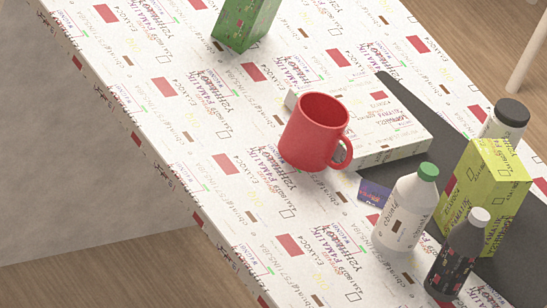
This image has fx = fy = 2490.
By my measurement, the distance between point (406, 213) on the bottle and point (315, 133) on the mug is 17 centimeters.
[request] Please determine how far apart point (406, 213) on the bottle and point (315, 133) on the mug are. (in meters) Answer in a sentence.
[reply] The Euclidean distance from point (406, 213) on the bottle to point (315, 133) on the mug measures 0.17 m.
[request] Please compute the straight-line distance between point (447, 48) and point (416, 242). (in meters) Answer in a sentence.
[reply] Measured point to point, point (447, 48) and point (416, 242) are 1.56 m apart.
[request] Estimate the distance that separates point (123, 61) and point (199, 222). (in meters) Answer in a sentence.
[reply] A string stretched from point (123, 61) to point (199, 222) would measure 0.29 m.
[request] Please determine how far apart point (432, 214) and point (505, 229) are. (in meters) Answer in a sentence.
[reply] In the real scene, point (432, 214) and point (505, 229) are separated by 0.11 m, point to point.
